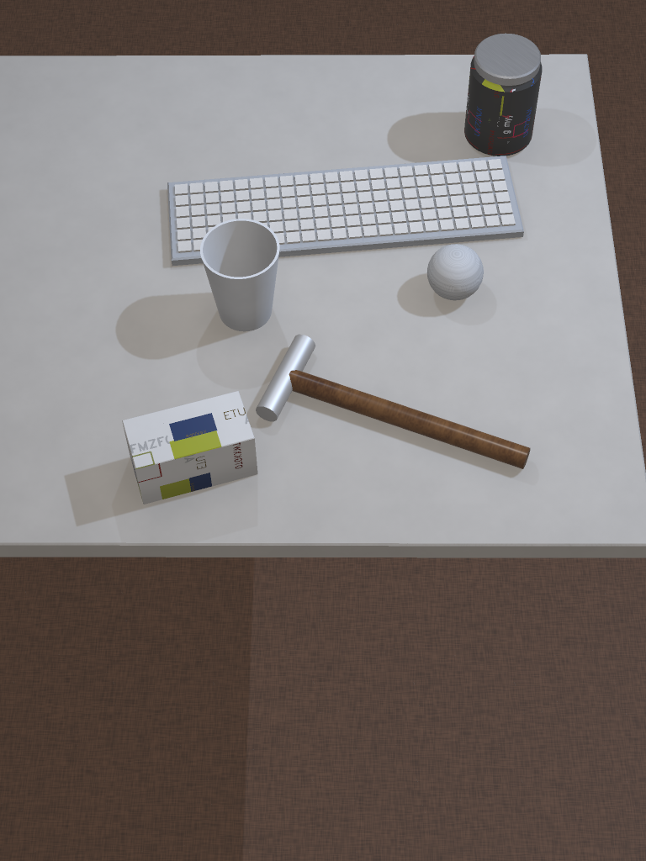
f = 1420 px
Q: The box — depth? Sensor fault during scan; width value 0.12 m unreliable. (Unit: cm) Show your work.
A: Physical span ≈ 13.0 cm
Opposite edges: (132, 462), (251, 432)
Apparent span = √((251 − 132)² + (462 − 432)²) = 123 px
Depth = focal length × physical span / apparent span = 1420 × 13.0 / 123 = 150.1 cm
